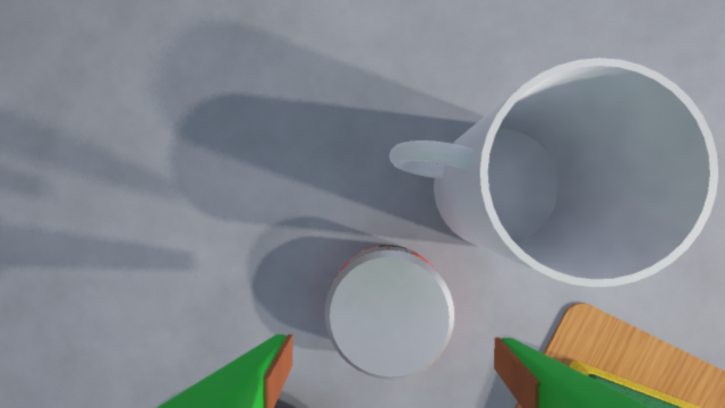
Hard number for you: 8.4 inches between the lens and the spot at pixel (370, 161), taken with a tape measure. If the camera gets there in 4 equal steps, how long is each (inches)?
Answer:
2.1 inches
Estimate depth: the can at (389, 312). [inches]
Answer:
7.1 inches
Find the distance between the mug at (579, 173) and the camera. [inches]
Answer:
7.1 inches
